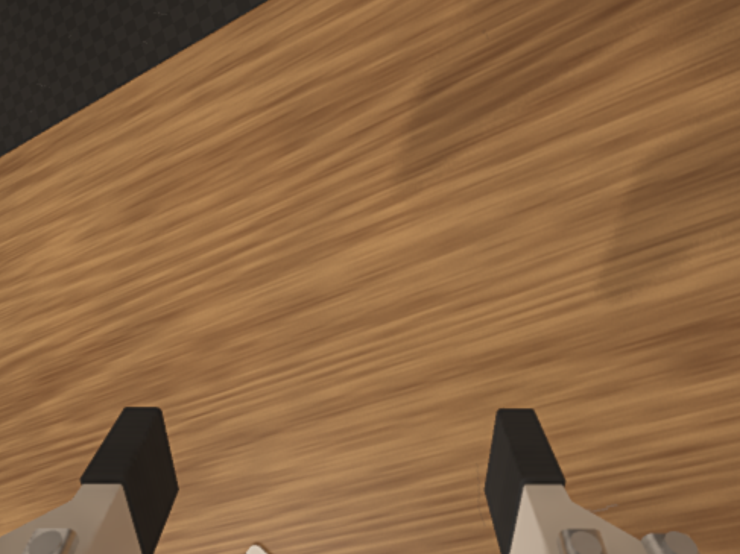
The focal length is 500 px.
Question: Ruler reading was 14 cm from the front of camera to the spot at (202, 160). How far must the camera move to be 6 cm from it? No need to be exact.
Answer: 8 cm

